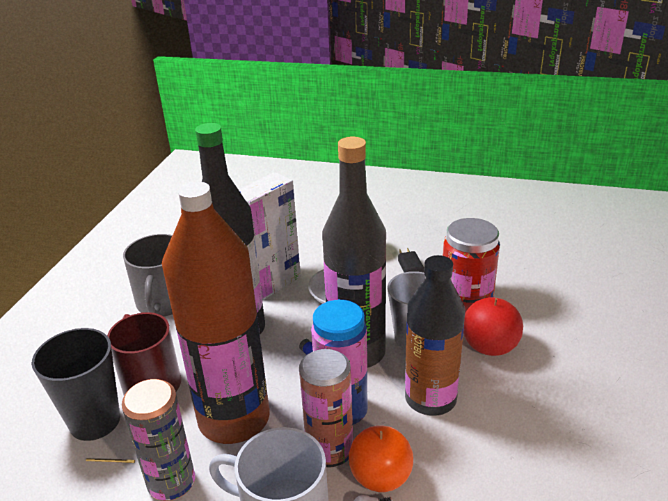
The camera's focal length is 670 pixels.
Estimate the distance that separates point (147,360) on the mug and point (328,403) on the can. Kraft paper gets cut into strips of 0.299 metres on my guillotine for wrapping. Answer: 0.242 metres
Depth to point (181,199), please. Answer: 0.631 metres or so.
